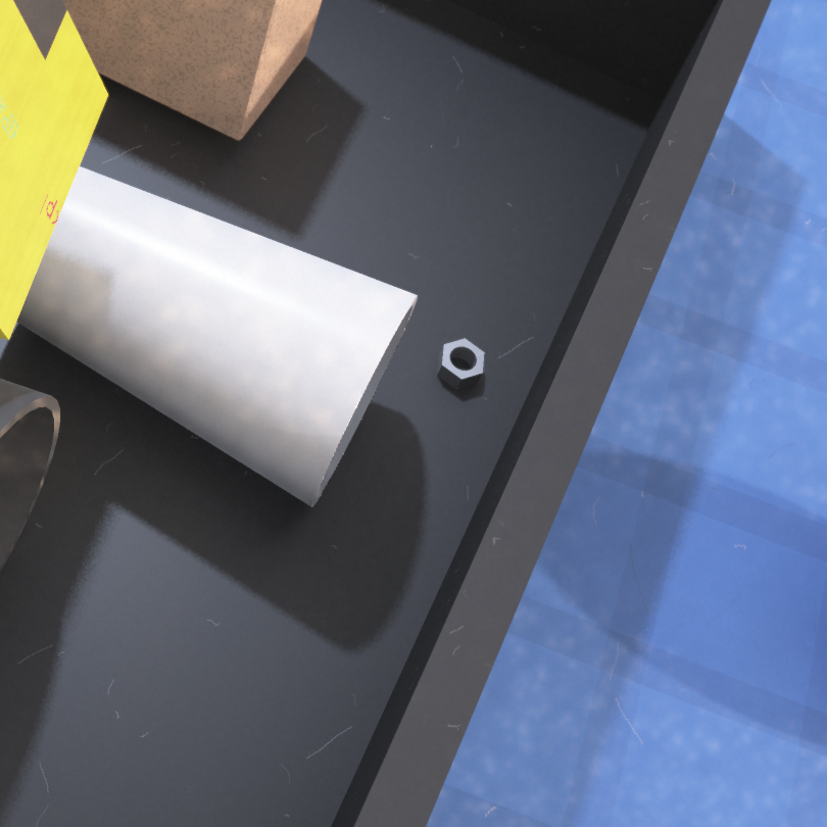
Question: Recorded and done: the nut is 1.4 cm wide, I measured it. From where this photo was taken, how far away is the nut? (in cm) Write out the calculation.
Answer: Physical size: about 1.4 cm (from the question)
Edges: (441, 350), (479, 377)
Apparent size = sqrt((479 - 441)^2 + (377 - 350)^2) = 47 px
Focal length: about 1480 px
Distance = focal length * physical size / apparent size = 1480 * 1.4 / 47 = 44.1 cm
